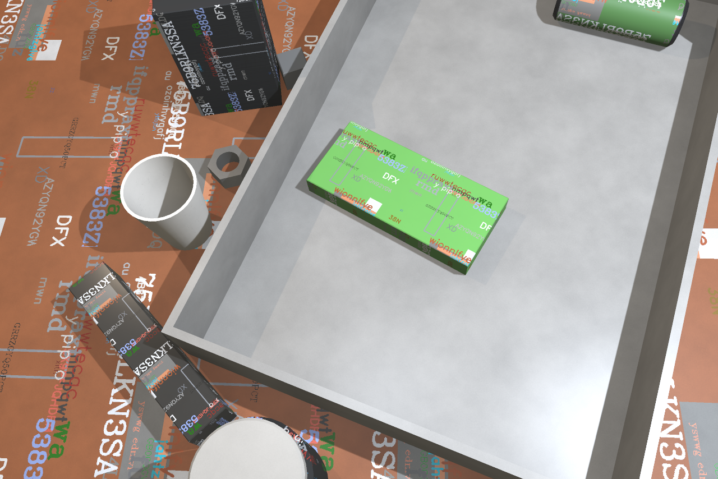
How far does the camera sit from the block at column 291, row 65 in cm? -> 69.9
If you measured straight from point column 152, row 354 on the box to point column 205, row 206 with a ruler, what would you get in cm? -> 15.1
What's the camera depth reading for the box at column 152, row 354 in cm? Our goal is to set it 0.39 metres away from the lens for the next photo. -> 55.9
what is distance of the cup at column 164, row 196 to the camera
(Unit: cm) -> 63.4
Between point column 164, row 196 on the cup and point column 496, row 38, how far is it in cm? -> 41.6
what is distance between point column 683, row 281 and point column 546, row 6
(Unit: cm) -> 38.8
